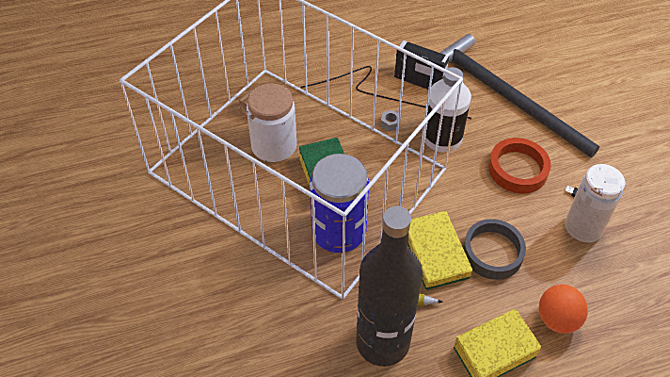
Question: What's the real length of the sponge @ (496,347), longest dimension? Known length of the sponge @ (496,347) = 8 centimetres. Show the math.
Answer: True size = 8.0 cm (as stated)
Answer: 8.0 cm
